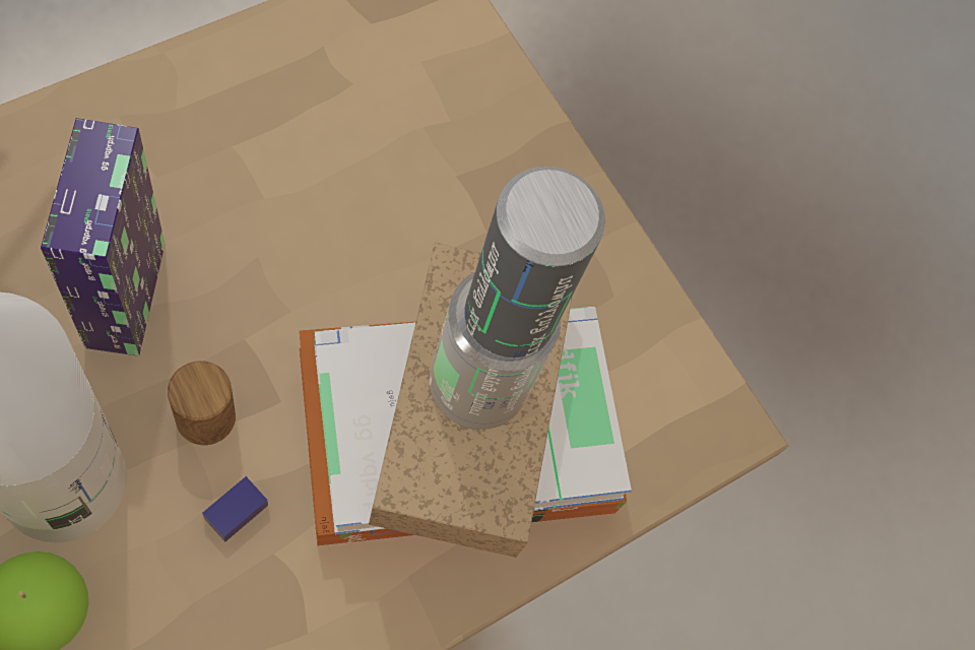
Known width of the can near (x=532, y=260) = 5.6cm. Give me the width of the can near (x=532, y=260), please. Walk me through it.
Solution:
Actual size = 5.6 cm, as given
There's nothing to calculate: the width is 5.6 cm.
